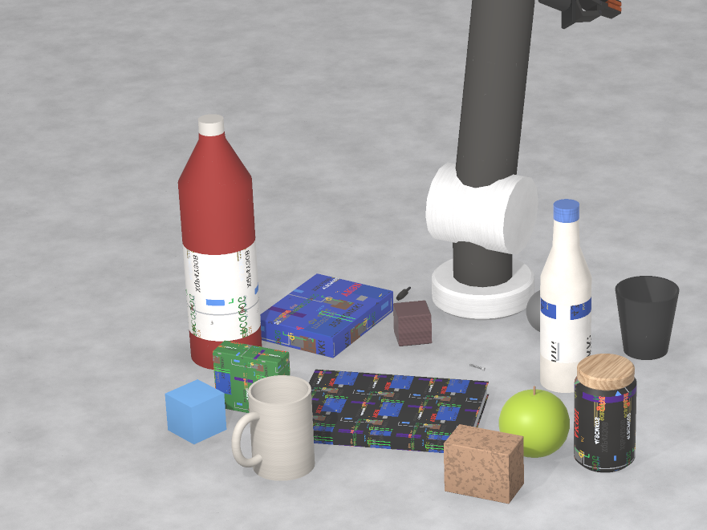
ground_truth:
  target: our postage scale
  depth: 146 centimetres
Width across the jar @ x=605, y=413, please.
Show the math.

Distance from the camera ≈ 252.5 cm
Opposite edges: (573, 412), (635, 413)
Span in the image = √((635 - 573)² + (413 - 412)²) = 62 px
Focal length ≈ 2300 px
True span = distance from the camera × span in the image / focal length = 252.5 × 62 / 2300 = 6.8 cm
